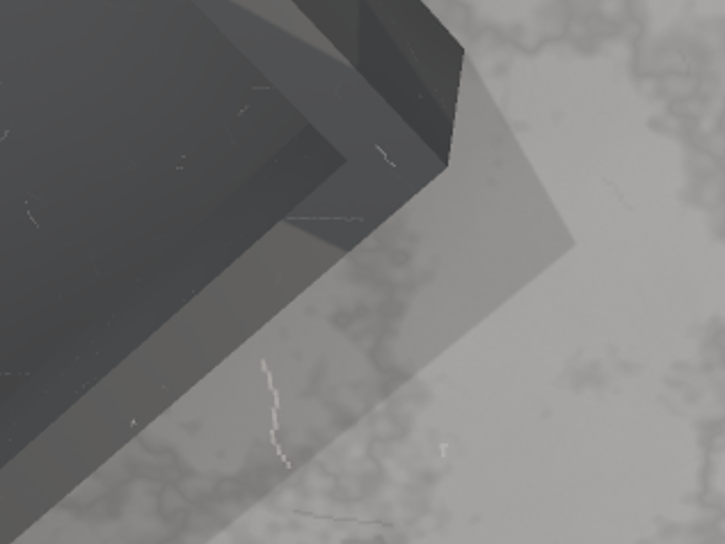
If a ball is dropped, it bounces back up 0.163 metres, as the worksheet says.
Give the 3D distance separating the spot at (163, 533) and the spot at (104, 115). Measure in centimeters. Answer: About 8.2 cm.
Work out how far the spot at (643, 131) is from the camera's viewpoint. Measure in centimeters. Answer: About 19.7 cm.
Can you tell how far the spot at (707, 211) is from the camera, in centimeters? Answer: About 20.1 cm.
